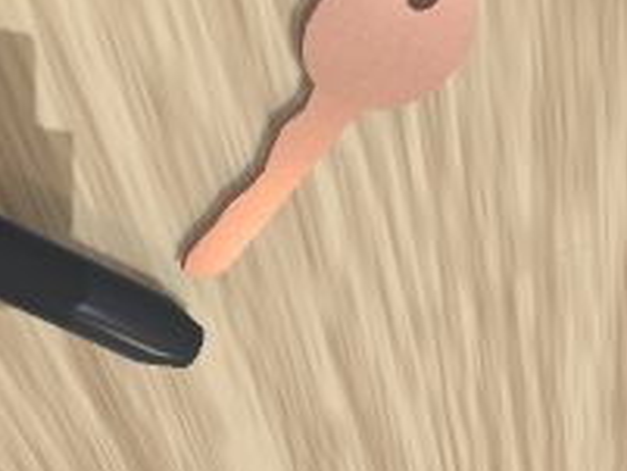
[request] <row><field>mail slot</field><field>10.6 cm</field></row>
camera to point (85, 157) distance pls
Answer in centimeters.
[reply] 15.1
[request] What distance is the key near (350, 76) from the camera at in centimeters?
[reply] 14.8
